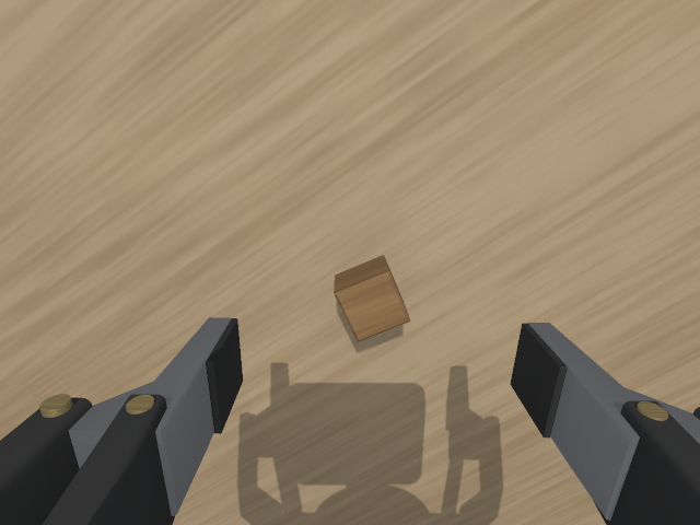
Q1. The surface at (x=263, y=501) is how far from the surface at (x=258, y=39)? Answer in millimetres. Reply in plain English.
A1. Close to 235 mm.

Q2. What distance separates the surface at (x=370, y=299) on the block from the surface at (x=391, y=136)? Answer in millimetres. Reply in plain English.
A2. 68 mm or so.

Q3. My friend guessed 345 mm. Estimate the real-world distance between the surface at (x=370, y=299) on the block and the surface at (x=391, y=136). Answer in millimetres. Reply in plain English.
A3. Somewhere around 68 mm.

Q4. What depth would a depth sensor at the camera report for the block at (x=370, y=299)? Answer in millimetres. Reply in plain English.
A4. It's 155 mm away.

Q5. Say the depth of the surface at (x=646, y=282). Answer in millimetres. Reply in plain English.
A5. It's roughly 182 mm from the lens.

